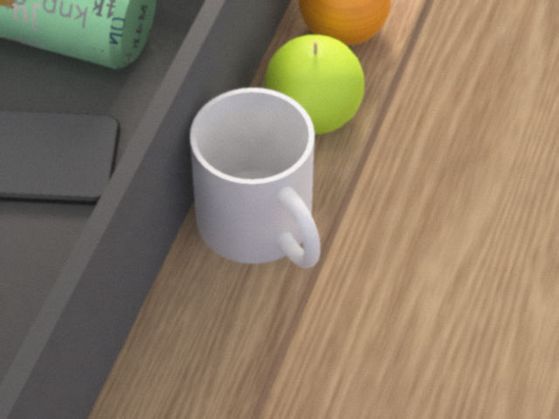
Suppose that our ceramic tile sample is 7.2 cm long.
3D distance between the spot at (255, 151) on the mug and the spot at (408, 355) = 96.2 cm.
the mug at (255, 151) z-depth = 98.5 cm.
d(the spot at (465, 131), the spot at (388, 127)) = 10.6 cm.
